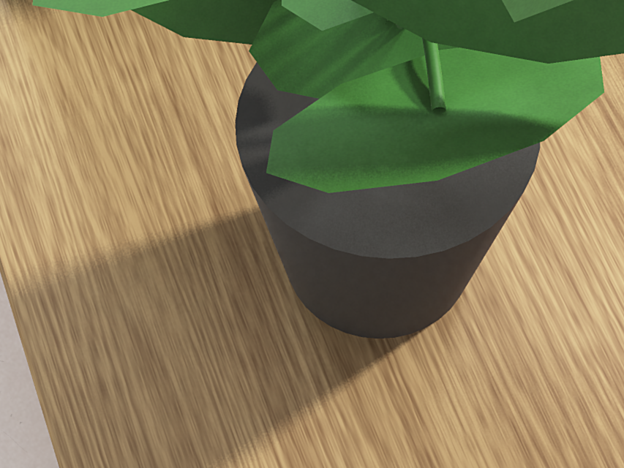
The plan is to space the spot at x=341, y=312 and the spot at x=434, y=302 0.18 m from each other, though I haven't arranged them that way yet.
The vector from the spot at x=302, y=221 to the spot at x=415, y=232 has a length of 0.043 m.
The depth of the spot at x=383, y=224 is 0.583 m.
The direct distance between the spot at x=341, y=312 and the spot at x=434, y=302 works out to 0.04 m.
